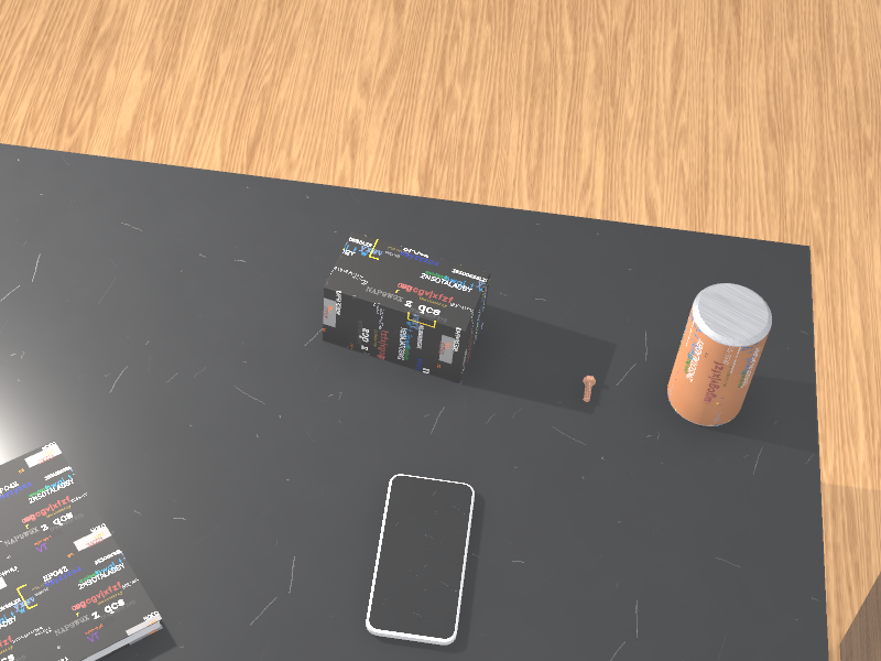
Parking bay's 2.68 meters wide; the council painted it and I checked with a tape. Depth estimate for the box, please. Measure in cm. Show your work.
True size: about 9.8 cm
Endpoints: (386, 359), (420, 252)
Size in pixels = sqrt((420 - 386)^2 + (359 - 252)^2) = 112 px
Focal length: about 1670 px
Depth = focal length * true size / size in pixels = 1670 * 9.8 / 112 = 146.1 cm
